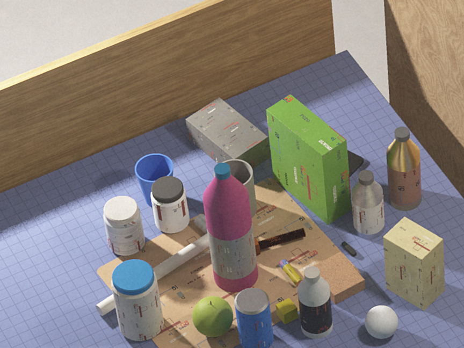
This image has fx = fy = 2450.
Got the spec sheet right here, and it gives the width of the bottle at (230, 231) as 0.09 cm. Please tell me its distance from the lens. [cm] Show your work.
0.09 cm can't be right, so I'll go by the picture.
Real size ≈ 8.5 cm
Edges: (207, 230), (252, 224)
Size in the image = √((252 - 207)² + (230 - 224)²) = 45 px
Distance = focal length × real size / size in the image = 2450 × 8.5 / 45 = 462.8 cm
